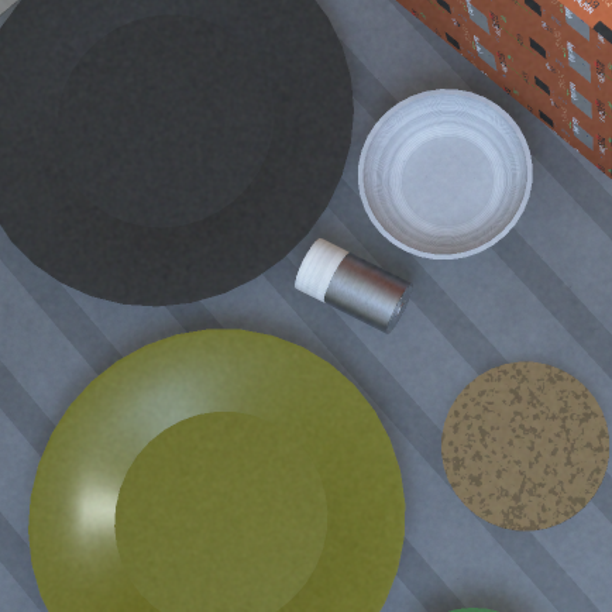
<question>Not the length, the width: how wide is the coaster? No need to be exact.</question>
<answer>Approximately 10 cm.</answer>
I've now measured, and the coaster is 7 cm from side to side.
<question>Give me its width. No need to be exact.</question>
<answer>7 cm</answer>
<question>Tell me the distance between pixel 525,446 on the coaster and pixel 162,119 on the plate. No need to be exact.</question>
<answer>Straight line: 21 cm.</answer>
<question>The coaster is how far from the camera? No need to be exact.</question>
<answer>That's 86 cm.</answer>
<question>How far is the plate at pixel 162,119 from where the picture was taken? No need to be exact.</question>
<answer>The depth is 90 cm.</answer>
